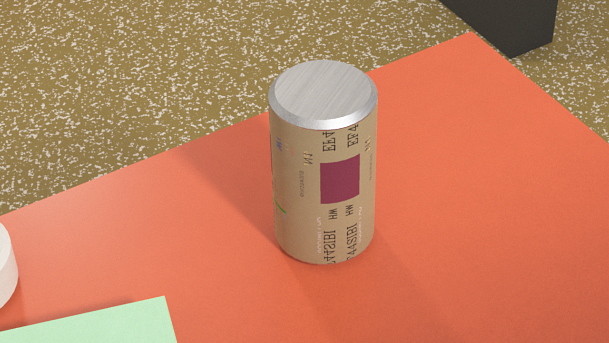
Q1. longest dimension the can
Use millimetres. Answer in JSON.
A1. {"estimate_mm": 132}

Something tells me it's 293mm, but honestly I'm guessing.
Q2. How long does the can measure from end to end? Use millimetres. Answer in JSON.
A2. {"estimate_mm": 132}

